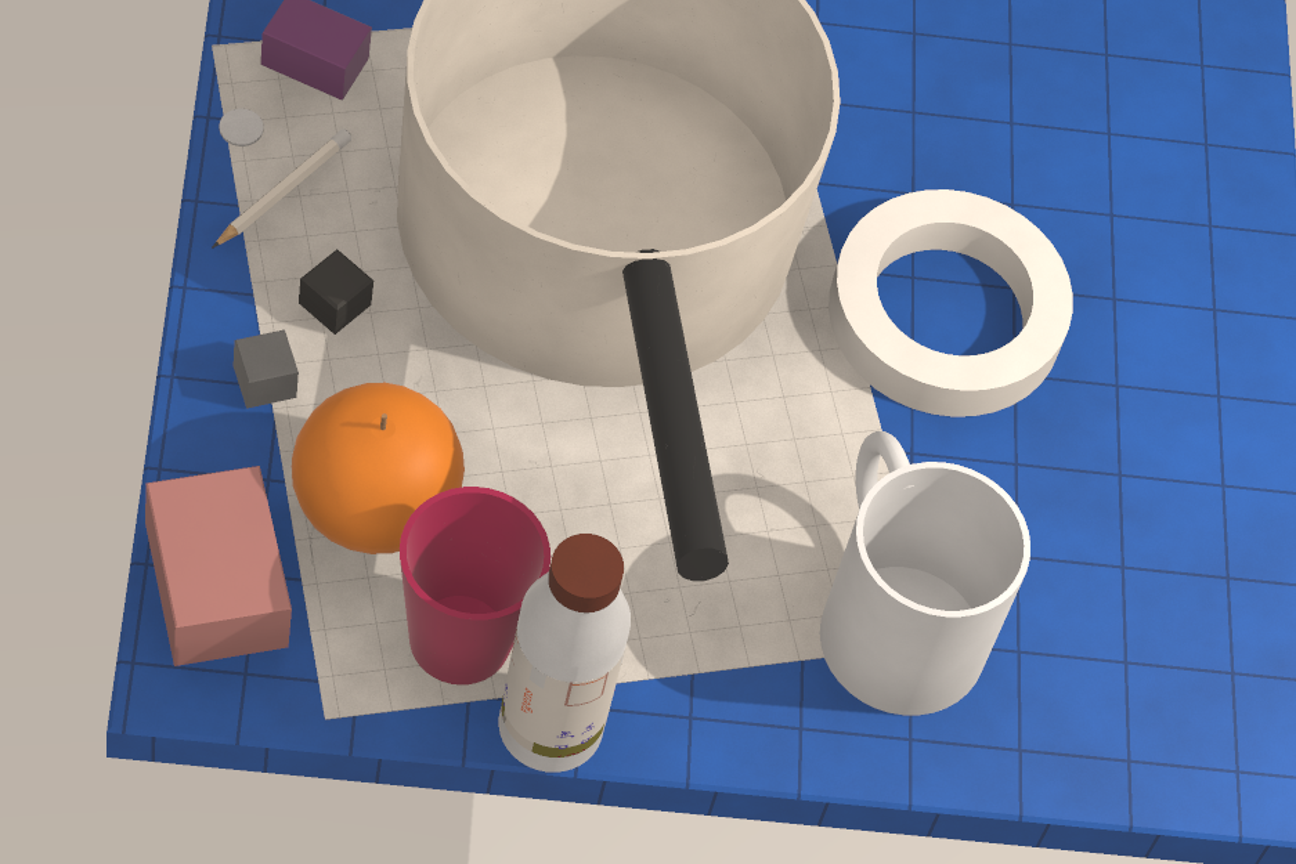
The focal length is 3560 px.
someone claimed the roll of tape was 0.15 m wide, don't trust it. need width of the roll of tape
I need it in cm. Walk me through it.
Distance from the camera: about 169.5 cm
Edges: (838, 266), (1062, 340)
Apparent size = sqrt((1062 - 838)^2 + (340 - 266)^2) = 236 px
Actual size = distance from the camera * apparent size / focal length = 169.5 * 236 / 3560 = 11.2 cm
